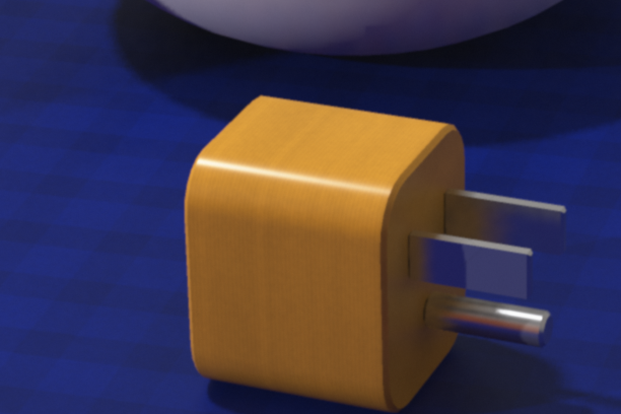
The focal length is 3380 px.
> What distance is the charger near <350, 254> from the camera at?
0.42 metres
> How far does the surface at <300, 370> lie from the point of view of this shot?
0.43 metres
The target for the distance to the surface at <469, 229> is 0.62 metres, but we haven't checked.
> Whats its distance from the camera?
0.44 metres
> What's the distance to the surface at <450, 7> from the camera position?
0.51 metres
